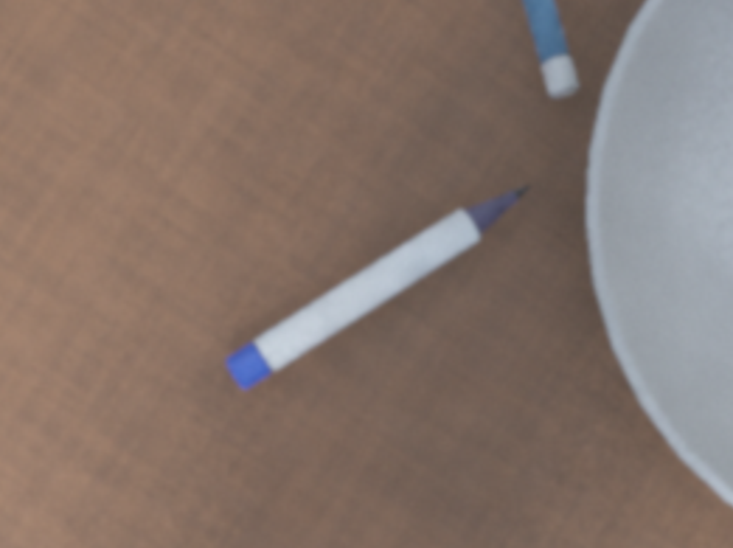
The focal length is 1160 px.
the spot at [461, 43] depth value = 357 millimetres.
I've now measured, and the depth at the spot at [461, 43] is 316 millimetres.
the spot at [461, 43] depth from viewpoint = 316 millimetres.
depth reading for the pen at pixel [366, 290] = 299 millimetres.
